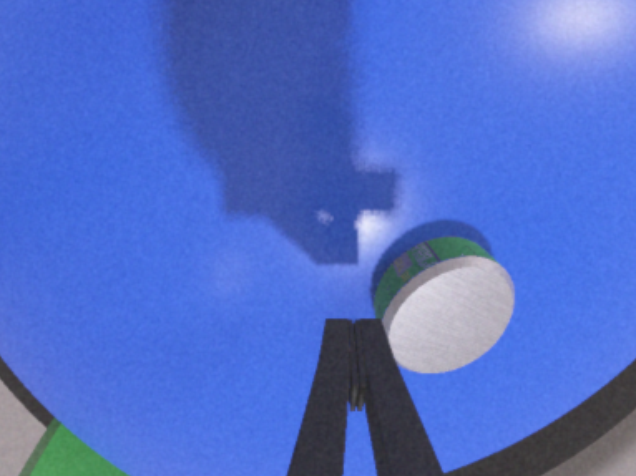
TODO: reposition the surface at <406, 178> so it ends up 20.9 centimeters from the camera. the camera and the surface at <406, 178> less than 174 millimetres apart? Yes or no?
yes
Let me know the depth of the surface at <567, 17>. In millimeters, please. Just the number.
100
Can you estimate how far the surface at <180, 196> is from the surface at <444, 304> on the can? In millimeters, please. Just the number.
159
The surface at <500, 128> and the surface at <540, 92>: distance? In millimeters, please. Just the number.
41
